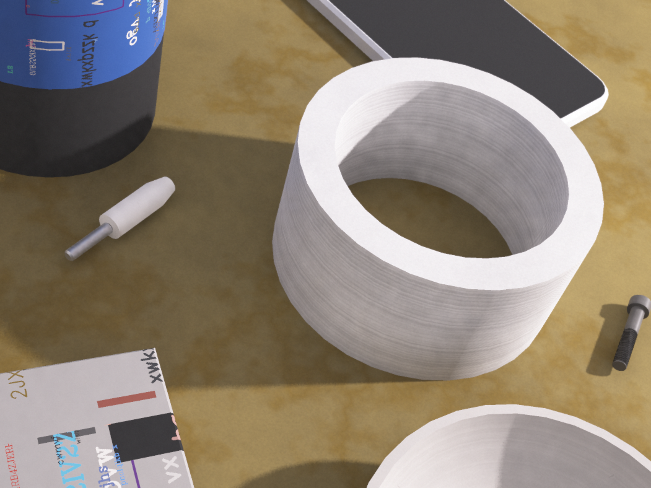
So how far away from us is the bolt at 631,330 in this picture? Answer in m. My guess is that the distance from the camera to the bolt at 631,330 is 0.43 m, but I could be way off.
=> Seen from the camera, the bolt at 631,330 lies at a depth of 0.358 m.
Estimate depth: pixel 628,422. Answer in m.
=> In camera coordinates, pixel 628,422 has a depth of 0.34 m.
